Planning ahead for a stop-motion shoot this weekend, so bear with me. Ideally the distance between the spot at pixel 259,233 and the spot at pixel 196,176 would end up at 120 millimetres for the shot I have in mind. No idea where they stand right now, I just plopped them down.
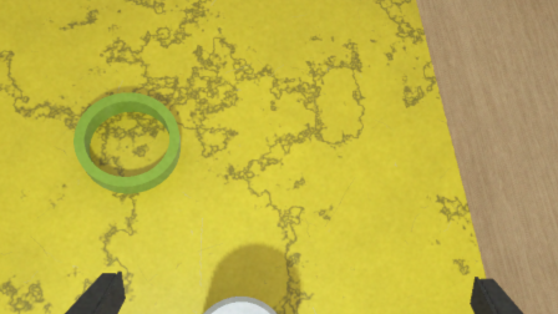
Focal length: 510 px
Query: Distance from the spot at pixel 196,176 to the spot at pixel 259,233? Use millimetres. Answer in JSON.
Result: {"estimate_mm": 84}
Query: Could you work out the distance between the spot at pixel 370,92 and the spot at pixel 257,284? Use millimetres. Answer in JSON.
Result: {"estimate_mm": 242}
